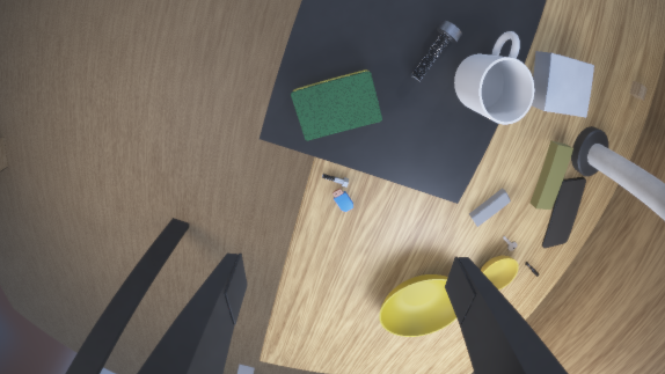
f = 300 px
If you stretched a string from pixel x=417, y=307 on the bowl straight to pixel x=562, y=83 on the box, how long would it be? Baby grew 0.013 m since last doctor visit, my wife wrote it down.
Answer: 0.479 m.
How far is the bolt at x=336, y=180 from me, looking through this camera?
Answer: 0.416 m.
